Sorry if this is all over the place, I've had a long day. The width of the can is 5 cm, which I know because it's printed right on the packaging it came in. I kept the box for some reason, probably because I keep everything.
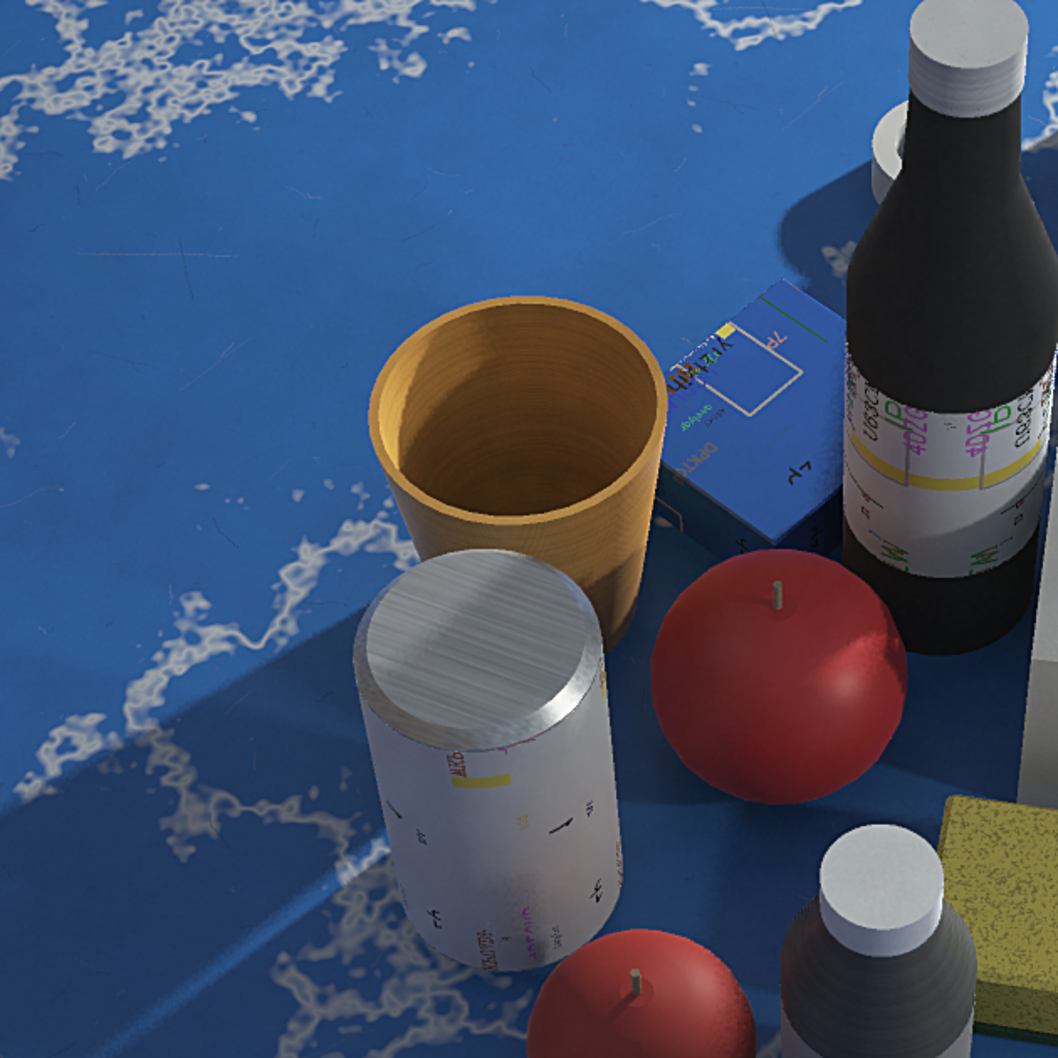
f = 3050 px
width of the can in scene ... 5 cm
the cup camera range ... 75 cm
